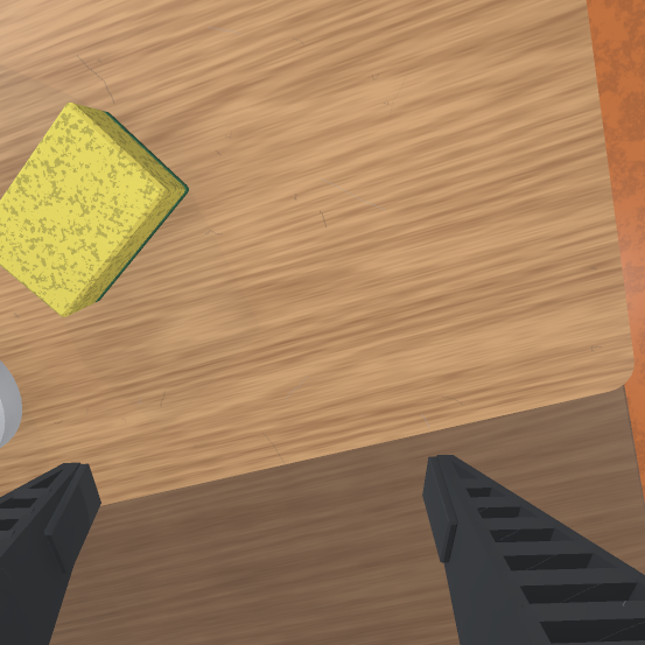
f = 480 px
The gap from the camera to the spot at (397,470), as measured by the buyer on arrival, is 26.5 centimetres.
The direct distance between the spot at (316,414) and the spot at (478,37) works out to 19.1 centimetres.
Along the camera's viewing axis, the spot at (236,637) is 30.9 centimetres out.
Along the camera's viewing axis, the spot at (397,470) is 26.5 centimetres out.
